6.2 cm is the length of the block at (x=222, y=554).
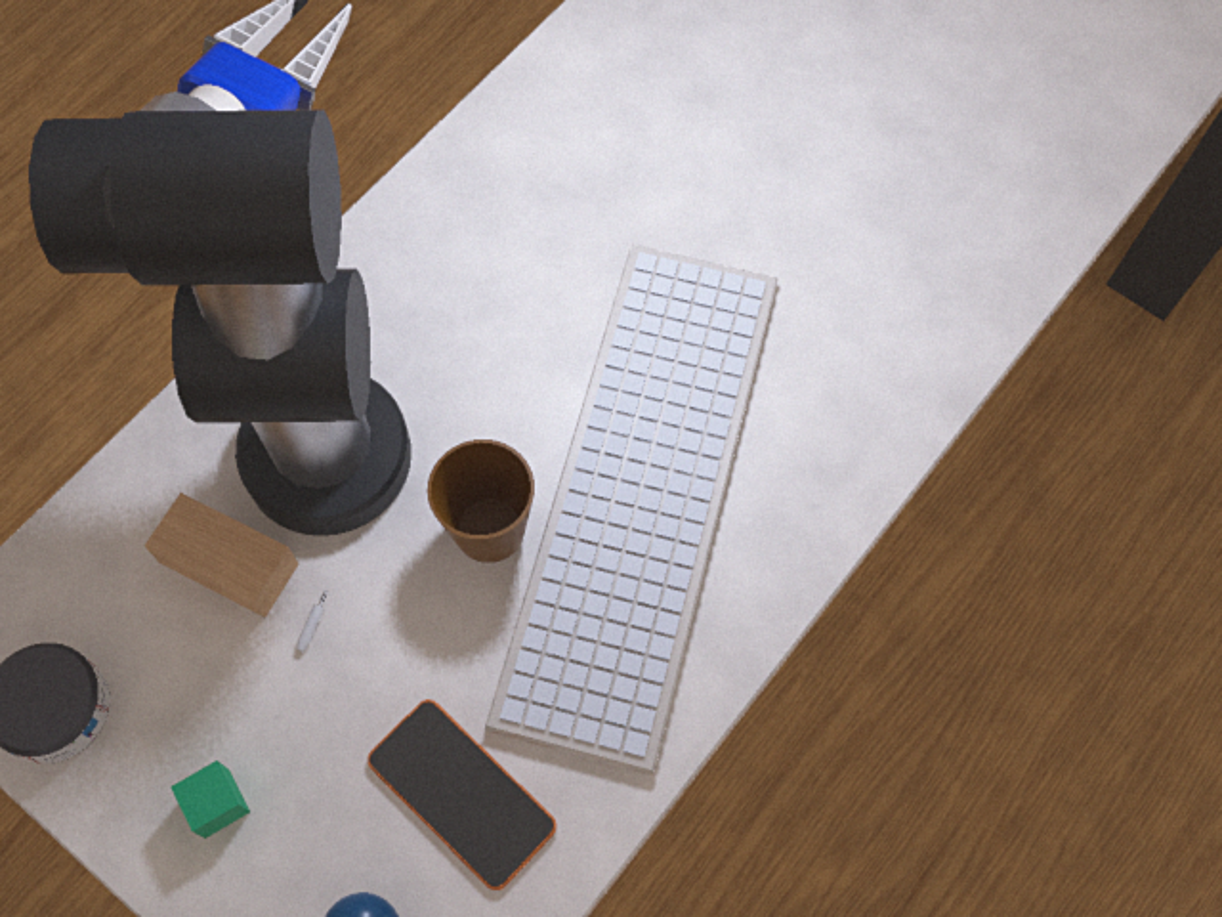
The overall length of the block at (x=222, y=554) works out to 6.2 cm.
